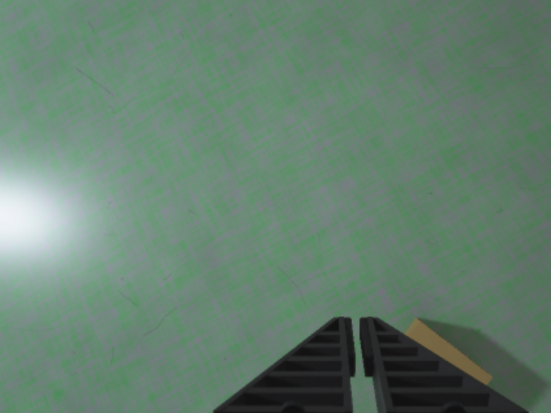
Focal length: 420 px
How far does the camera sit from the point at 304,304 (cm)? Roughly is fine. About 27 cm.
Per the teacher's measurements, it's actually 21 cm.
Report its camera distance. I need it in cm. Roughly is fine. The camera is 21 cm from the point at 304,304.
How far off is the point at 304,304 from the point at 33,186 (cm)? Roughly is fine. Straight line: 17 cm.
